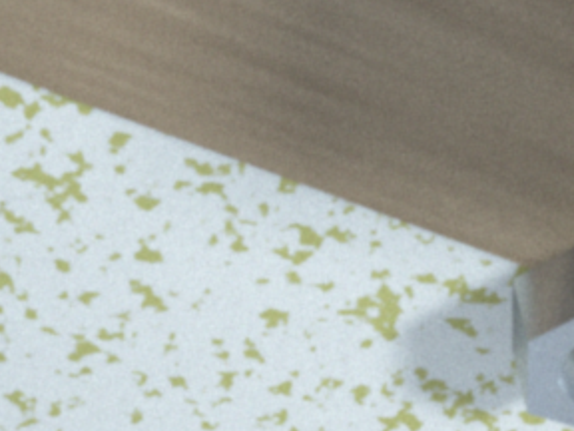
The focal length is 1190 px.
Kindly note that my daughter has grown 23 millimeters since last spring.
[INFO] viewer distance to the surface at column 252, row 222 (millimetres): 256
